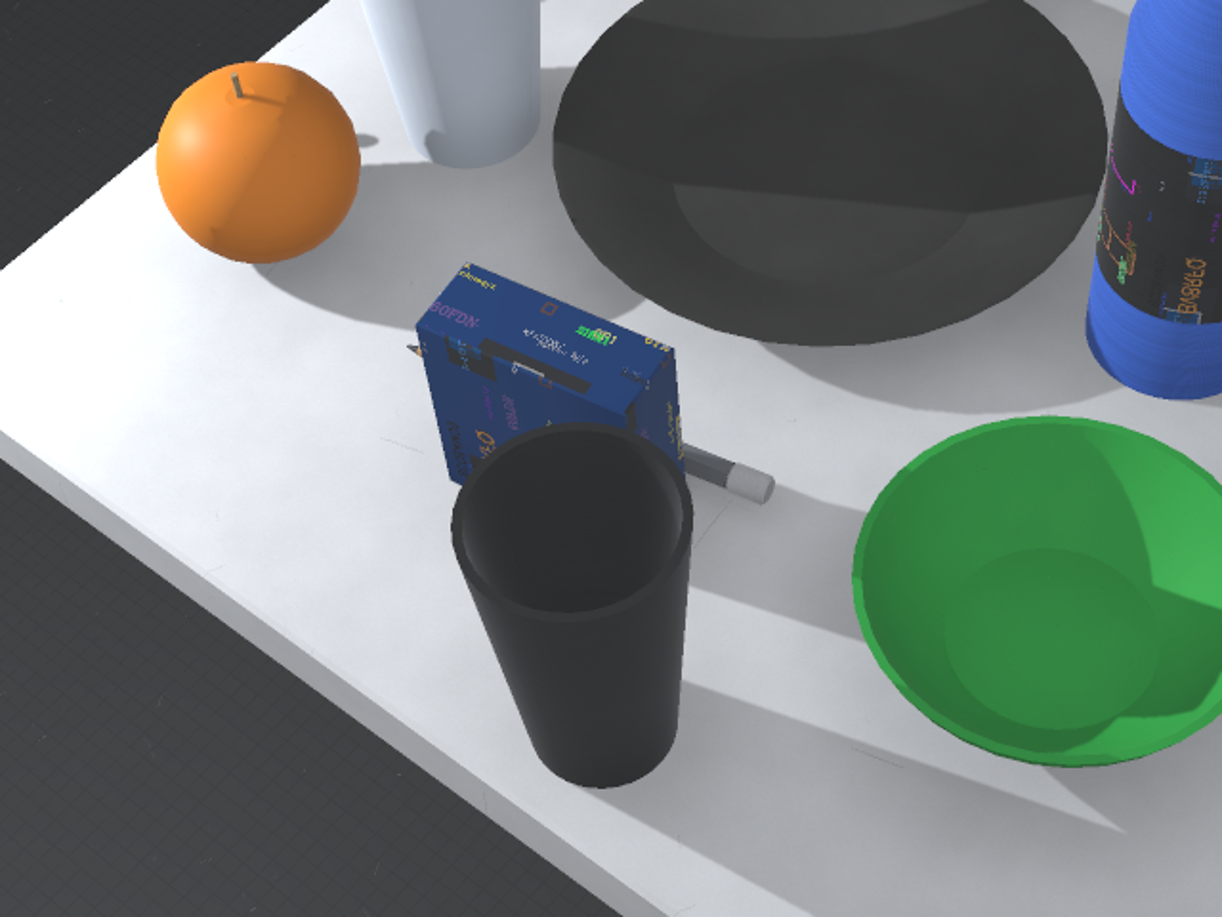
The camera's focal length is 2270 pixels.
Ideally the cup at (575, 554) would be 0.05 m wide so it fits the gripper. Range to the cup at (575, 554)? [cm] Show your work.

Physical span: about 5.8 cm
Edges: (476, 605), (686, 605)
Span in the image = 686 - 476 = 210 px
Distance from the camera = focal length * physical span / span in the image = 2270 * 5.8 / 210 = 62.7 cm
